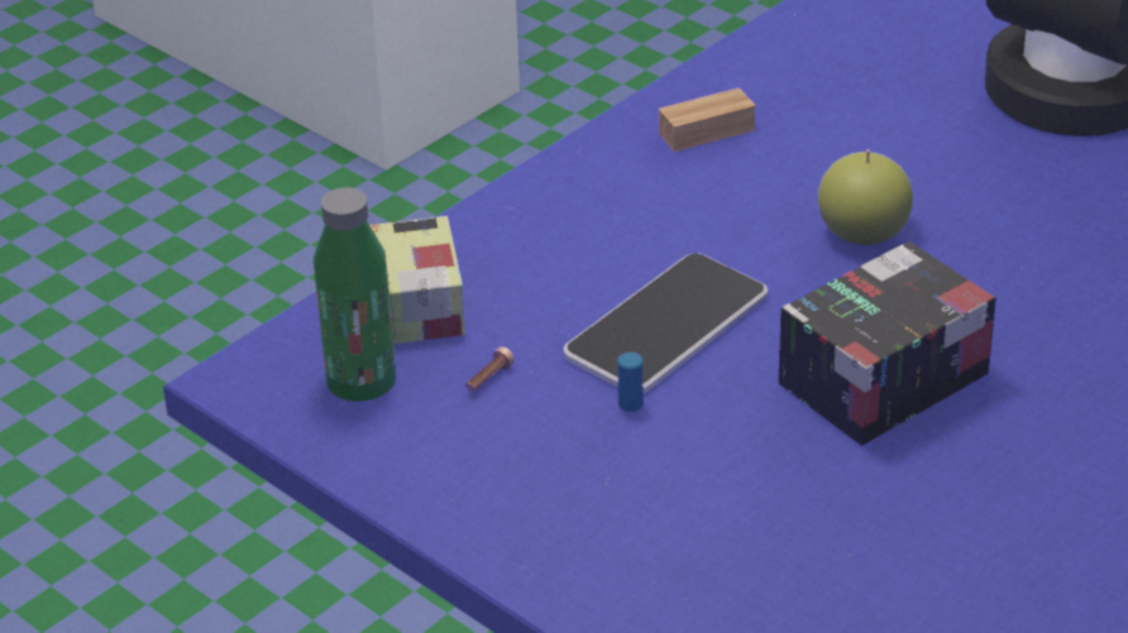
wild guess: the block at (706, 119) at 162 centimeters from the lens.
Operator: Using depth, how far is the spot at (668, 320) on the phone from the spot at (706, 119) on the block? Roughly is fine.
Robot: approx. 24 centimeters
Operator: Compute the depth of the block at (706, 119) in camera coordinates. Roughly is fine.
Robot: approx. 183 centimeters
